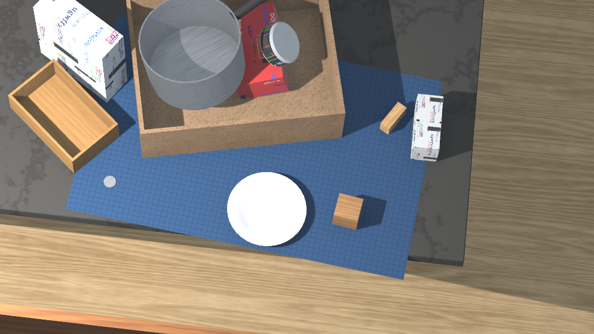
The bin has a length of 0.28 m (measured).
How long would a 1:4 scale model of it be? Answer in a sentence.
Going by the figure you gave, it's 0.07 m.
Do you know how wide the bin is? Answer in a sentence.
Measured across, the bin comes to 0.18 m.
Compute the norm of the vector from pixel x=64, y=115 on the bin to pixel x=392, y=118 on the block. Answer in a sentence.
From pixel x=64, y=115 on the bin to pixel x=392, y=118 on the block it is 0.88 m.
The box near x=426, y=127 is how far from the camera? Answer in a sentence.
In camera coordinates, the box near x=426, y=127 has a depth of 5.24 m.
